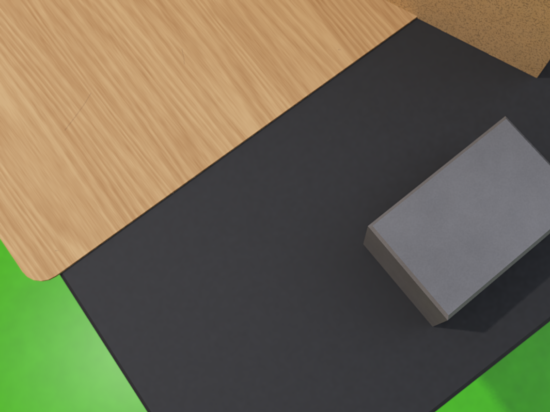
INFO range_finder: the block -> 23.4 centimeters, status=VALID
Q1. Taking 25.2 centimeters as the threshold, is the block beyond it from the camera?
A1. No

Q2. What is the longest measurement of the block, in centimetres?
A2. 7.5 centimeters

